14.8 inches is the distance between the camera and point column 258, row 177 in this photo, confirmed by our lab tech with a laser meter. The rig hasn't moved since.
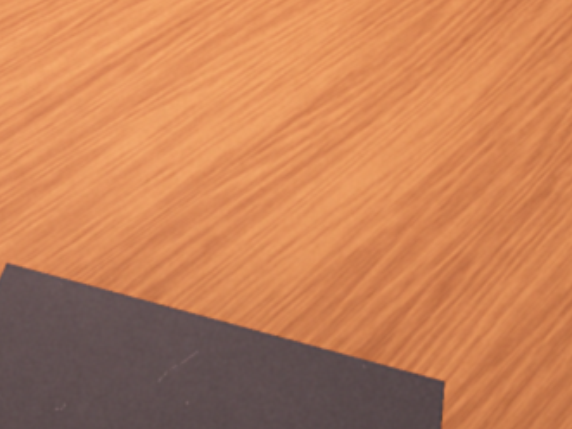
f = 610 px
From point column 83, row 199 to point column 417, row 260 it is 7.8 inches.
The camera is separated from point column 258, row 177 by 14.8 inches.
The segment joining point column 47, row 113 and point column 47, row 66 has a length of 1.6 inches.
